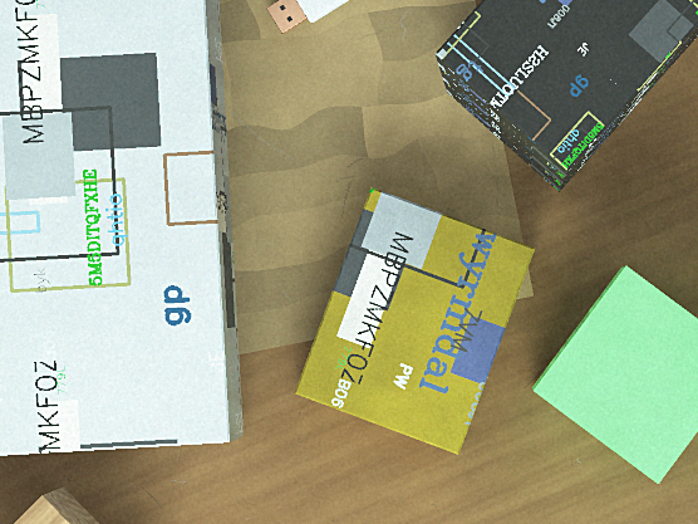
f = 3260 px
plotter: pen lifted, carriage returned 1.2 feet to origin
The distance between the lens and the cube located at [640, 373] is 4 feet.
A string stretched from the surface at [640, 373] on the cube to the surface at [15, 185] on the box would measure 0.8 feet.
